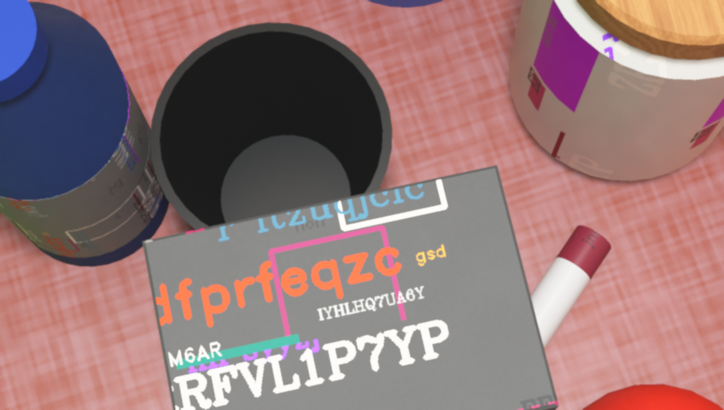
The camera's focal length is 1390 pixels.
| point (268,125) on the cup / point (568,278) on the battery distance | 4.7 in |
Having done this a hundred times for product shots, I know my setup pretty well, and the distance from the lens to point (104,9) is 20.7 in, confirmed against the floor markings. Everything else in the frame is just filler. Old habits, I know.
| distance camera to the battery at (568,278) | 19 in |
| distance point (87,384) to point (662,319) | 8 in |
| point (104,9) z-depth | 20.7 in |
